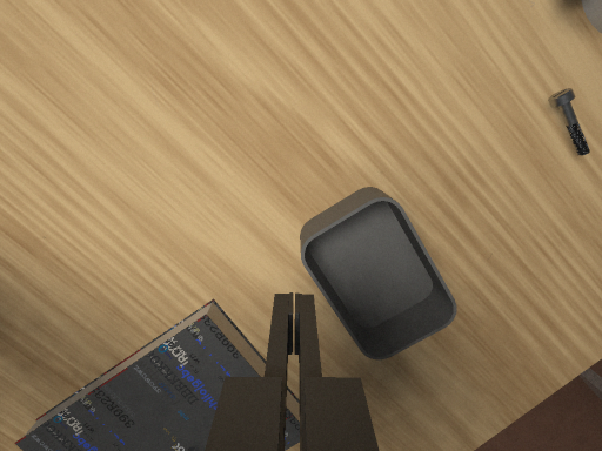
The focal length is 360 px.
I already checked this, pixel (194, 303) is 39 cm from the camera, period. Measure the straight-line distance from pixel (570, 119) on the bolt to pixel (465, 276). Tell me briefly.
I get 17.6 cm.
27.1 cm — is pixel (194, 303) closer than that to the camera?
Nope
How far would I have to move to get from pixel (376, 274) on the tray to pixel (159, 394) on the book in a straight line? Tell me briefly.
Straight line: 25.8 cm.
